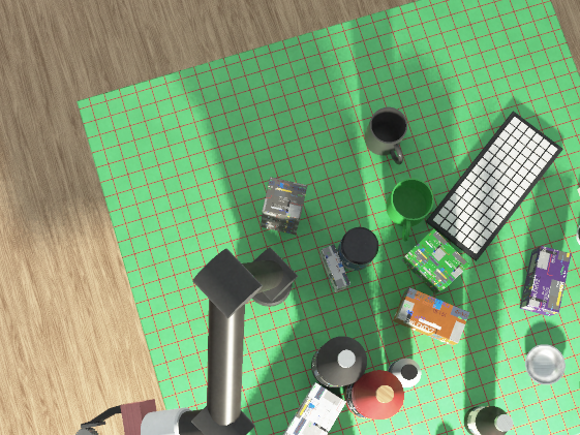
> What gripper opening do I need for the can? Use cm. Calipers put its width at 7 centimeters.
7 centimeters
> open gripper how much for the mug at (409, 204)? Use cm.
8 centimeters
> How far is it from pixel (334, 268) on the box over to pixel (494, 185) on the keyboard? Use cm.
38 centimeters
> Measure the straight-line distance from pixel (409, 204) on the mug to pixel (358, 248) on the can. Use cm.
19 centimeters
